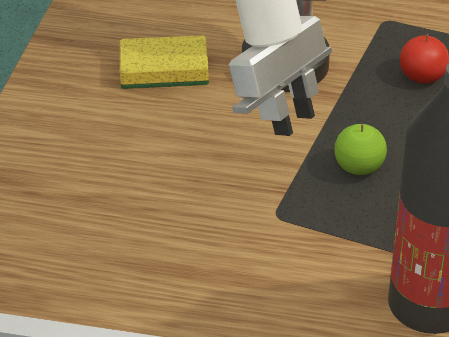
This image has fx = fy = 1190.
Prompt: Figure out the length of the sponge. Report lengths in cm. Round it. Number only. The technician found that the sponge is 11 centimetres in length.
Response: 11

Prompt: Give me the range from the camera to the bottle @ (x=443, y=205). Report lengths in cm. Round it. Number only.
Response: 108

